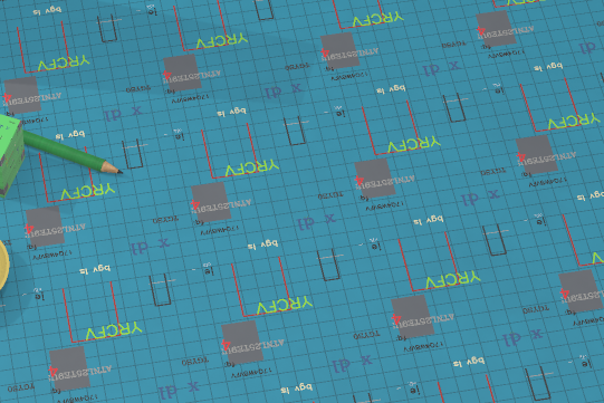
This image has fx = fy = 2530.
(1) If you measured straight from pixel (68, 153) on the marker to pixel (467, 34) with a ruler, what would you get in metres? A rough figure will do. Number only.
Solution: 0.5
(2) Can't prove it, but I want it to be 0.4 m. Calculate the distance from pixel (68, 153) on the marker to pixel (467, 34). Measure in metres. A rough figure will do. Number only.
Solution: 0.5
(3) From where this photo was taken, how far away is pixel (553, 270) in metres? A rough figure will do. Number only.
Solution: 2.6
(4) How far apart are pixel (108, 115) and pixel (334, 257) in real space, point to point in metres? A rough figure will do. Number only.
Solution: 0.3
